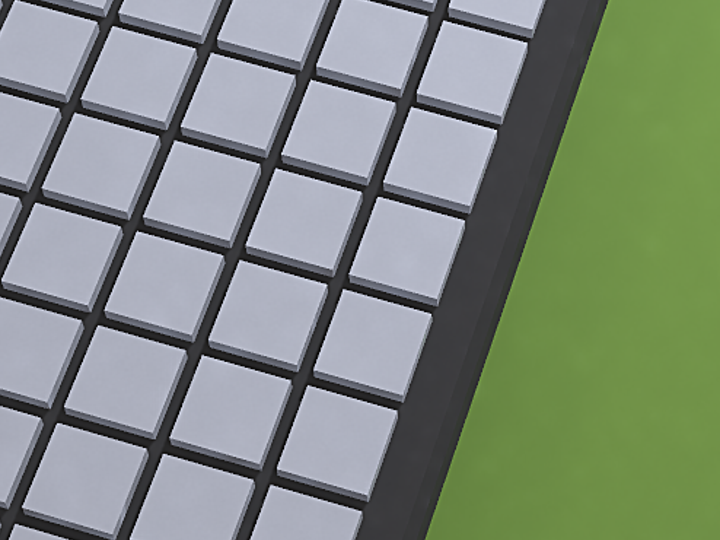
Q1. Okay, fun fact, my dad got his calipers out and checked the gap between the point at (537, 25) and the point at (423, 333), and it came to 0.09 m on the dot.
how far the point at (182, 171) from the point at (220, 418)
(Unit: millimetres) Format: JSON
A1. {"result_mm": 65}

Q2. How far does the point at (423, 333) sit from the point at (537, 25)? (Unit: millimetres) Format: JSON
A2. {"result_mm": 90}

